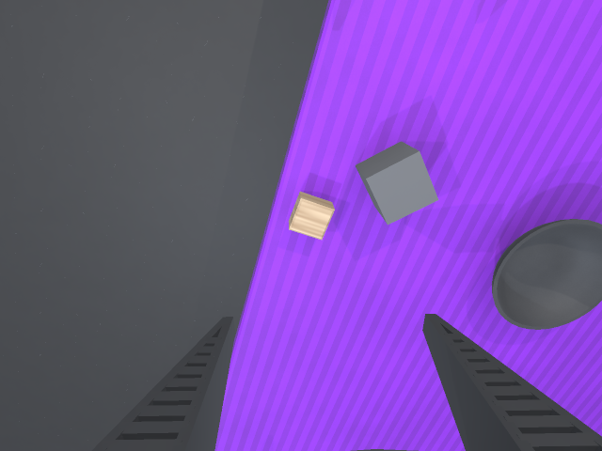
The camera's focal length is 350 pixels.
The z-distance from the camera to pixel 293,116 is 0.81 metres.
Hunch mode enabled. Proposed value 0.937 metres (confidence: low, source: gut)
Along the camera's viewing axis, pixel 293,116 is 0.81 metres out.
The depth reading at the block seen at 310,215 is 0.235 metres.
